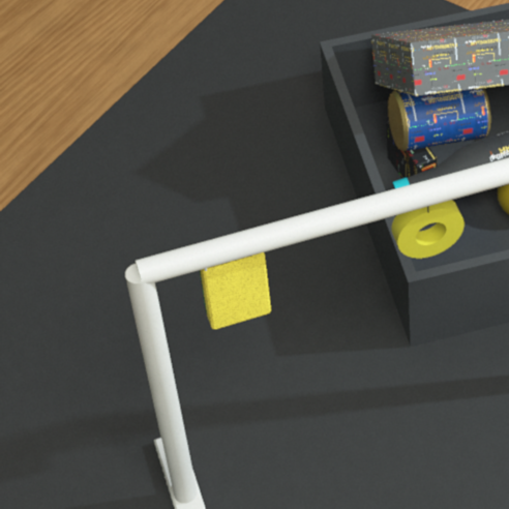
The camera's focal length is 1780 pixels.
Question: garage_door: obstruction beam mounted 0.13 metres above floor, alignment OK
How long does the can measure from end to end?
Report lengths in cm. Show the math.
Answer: Depth ≈ 215.7 cm
Edge pixels: (389, 120), (490, 118)
Apparent span = √((490 − 389)² + (120 − 118)²) = 101 px
True span = depth × apparent span / focal length = 215.7 × 101 / 1780 = 12.2 cm
